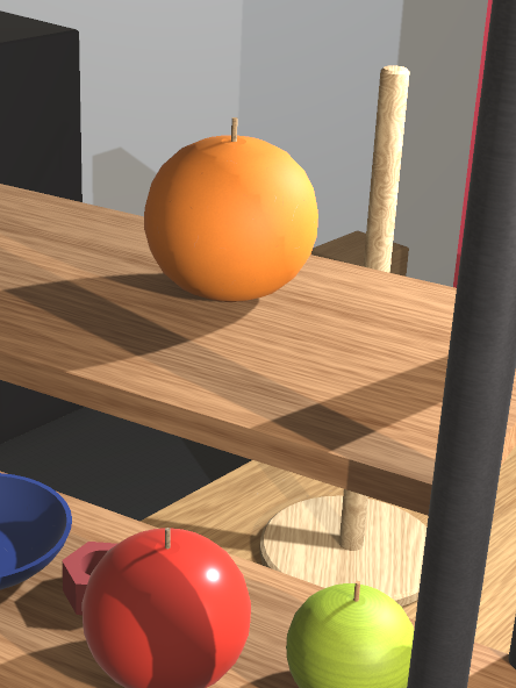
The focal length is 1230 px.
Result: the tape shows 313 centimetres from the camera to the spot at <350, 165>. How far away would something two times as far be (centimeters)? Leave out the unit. 626
